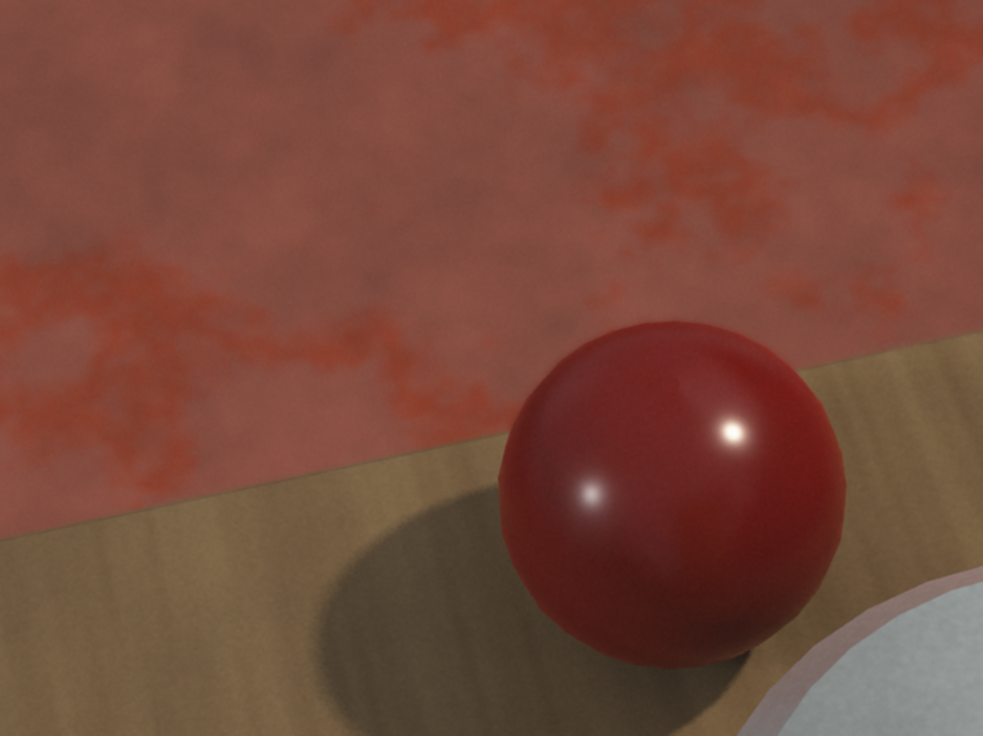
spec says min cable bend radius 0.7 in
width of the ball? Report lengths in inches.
1.7 in.

